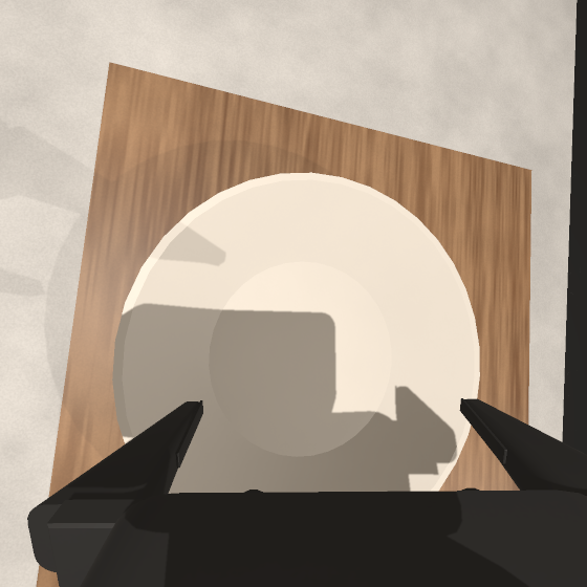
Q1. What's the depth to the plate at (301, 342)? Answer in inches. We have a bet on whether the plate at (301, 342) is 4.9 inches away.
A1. 6.7 inches, roughly.

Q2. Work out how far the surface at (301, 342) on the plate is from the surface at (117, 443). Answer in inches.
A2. My estimate is 3.3 inches.

